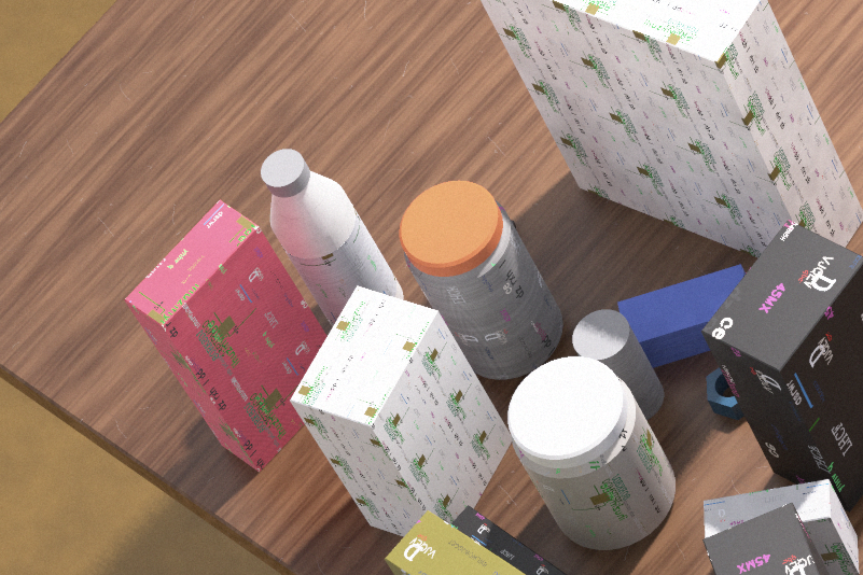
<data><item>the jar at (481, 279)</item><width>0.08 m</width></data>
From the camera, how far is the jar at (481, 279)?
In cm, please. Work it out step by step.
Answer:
Actual span = 8.0 cm (your figure)
Edge pixels: (432, 306), (528, 253)
Apparent span = √((528 - 432)² + (306 - 253)²) = 110 px
Focal length ≈ 5430 px
Depth = focal length · actual span / apparent span = 5430 · 8.0 / 110 = 394.9 cm
